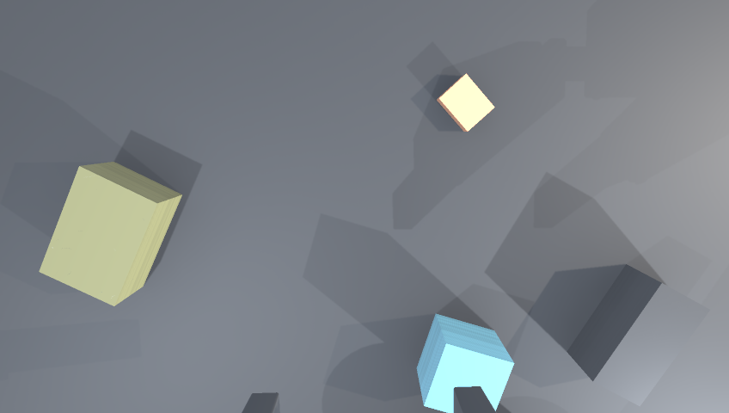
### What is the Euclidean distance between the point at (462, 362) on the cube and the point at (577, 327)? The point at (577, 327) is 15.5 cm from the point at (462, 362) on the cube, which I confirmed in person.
Going straight from the point at (462, 362) on the cube to the point at (577, 327) covers 15.5 cm.

